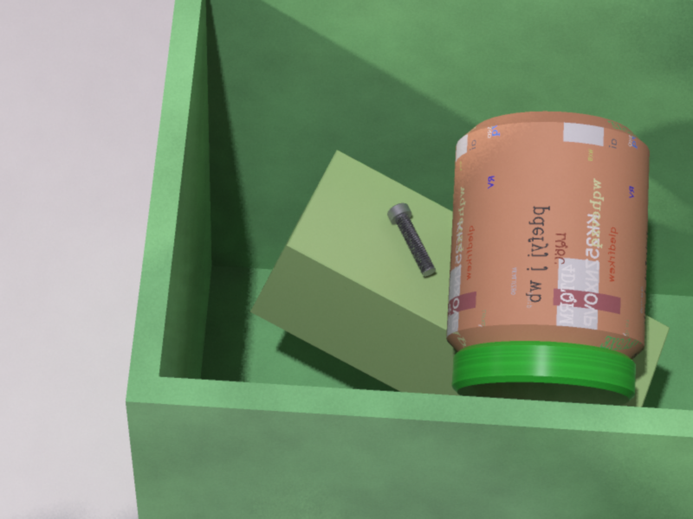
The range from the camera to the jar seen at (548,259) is 653 mm.
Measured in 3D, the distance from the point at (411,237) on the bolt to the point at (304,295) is 50 mm.
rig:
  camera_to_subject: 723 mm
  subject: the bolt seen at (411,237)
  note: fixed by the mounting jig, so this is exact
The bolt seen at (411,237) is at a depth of 723 mm.
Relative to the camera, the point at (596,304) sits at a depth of 652 mm.
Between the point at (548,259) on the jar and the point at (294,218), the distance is 216 mm.
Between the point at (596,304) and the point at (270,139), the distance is 200 mm.
